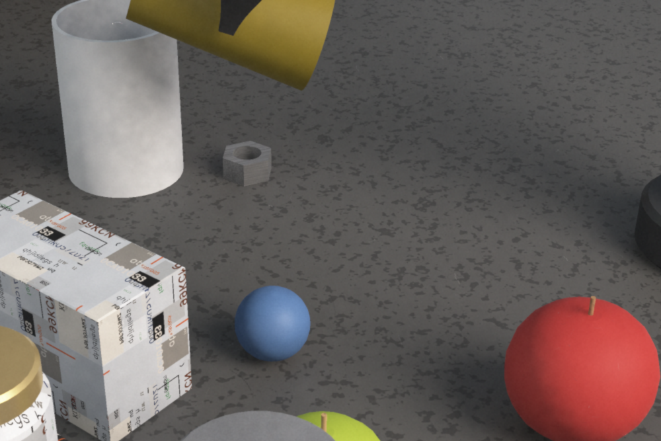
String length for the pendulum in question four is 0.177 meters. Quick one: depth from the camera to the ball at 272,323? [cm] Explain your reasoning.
Physical span ~ 4.1 cm
Edge pixels: (234, 323), (309, 323)
Span in pixels = 309 - 234 = 75 px
Focal length ~ 1250 px
Distance = focal length * physical span / span in pixels = 1250 * 4.1 / 75 = 68.3 cm
